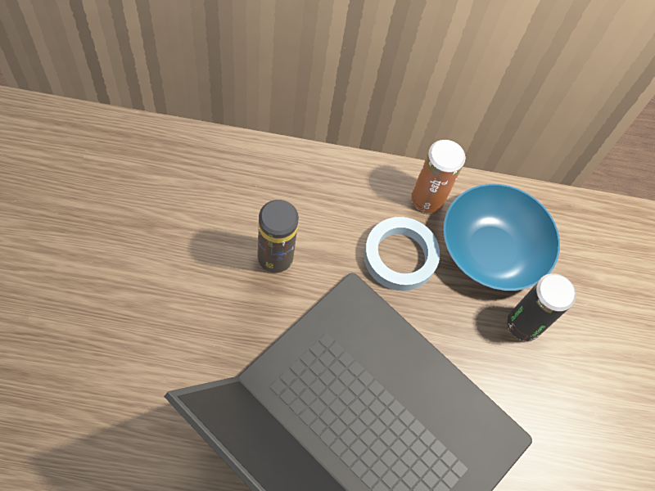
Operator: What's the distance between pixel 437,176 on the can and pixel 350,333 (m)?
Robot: 0.256
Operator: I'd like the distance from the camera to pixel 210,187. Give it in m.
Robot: 1.154
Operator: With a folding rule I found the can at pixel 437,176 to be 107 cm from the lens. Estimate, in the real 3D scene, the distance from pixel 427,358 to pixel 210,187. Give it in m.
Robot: 0.417
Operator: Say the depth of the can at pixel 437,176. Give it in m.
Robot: 1.07
